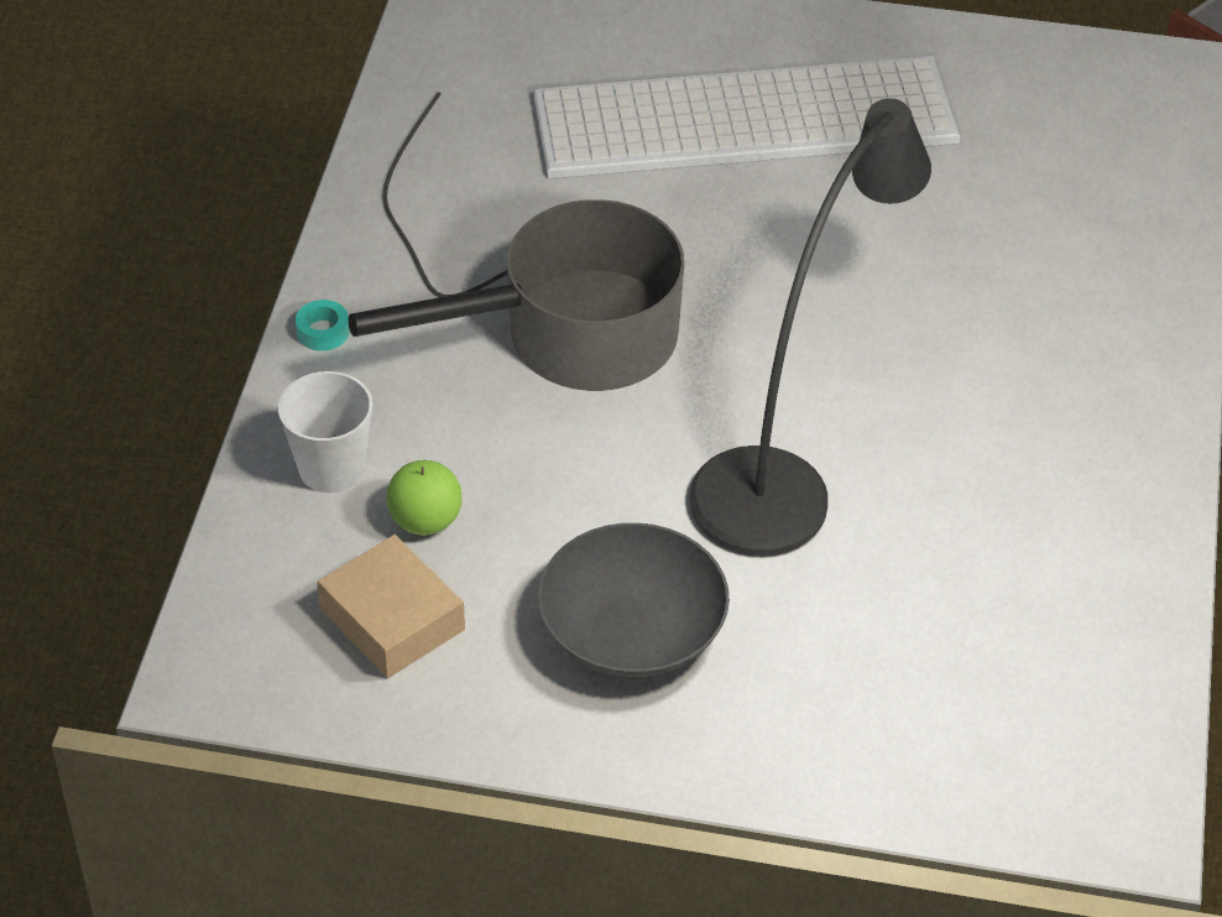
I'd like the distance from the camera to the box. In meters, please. 2.35 meters
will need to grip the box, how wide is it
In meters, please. 0.11 meters
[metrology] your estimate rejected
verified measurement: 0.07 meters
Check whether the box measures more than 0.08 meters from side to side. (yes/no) no
